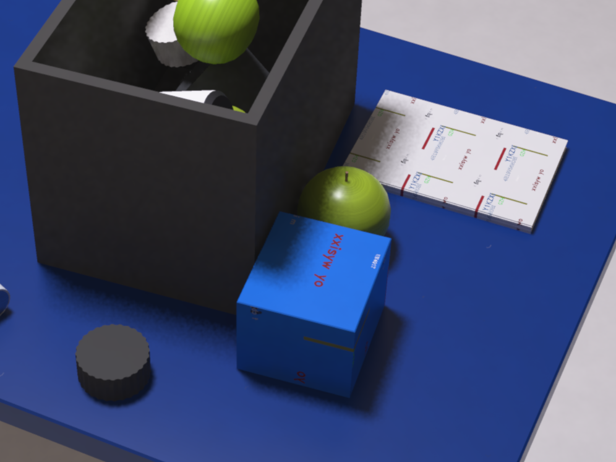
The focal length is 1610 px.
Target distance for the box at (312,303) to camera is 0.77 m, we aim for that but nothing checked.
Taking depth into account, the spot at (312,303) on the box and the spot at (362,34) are 0.46 m apart.
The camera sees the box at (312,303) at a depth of 1.28 m.
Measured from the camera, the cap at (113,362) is 1.3 m away.
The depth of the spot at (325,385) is 1.31 m.
